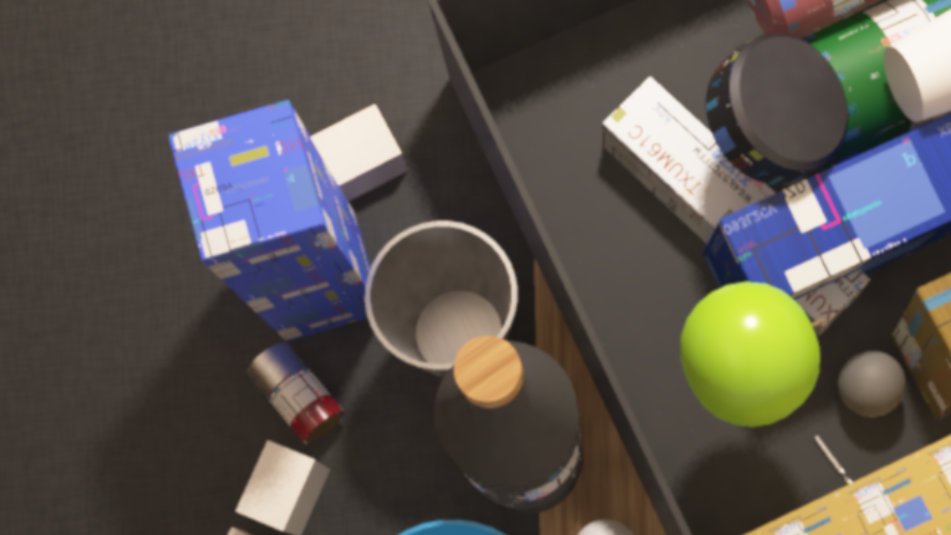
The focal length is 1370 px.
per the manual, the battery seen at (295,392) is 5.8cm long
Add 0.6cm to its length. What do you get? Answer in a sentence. That comes to 6.4cm.
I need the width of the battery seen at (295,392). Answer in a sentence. The true width of the battery seen at (295,392) is 2.8cm.
